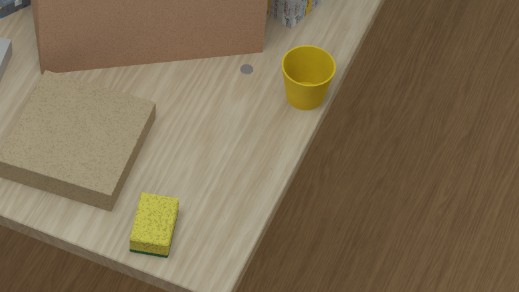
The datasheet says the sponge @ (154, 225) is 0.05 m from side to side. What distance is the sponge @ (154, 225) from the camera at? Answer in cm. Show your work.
True span = 5.0 cm (as stated)
Endpoints: (134, 220), (174, 229)
Span in the image = √((174 − 134)² + (229 − 220)²) = 41 px
Focal length ≈ 1780 px
Distance = focal length × true span / span in the image = 1780 × 5.0 / 41 = 217.1 cm
